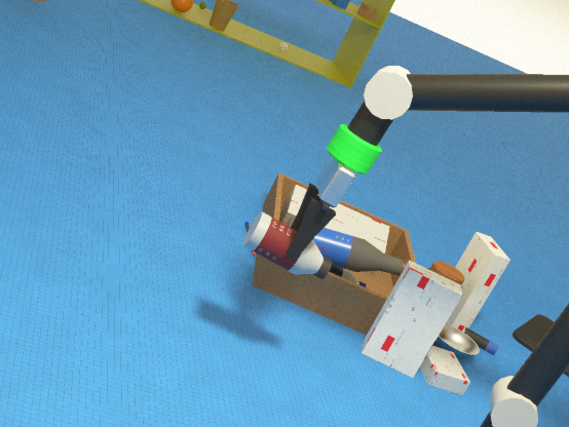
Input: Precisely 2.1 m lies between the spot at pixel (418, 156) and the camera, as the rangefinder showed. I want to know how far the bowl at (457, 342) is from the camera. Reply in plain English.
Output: The depth is 1.24 m.
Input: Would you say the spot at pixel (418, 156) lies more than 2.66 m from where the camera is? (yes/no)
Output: no
